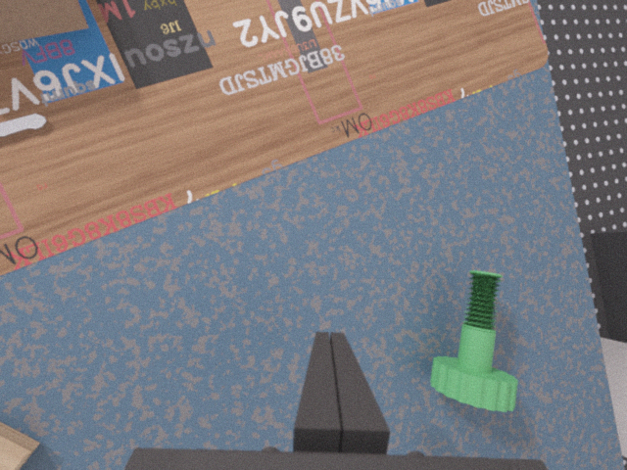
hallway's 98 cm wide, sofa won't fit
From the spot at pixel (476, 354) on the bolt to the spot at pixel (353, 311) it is 7.8 cm.
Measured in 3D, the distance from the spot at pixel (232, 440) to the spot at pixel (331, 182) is 16.6 cm.
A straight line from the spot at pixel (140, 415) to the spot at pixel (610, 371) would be 134.3 cm long.
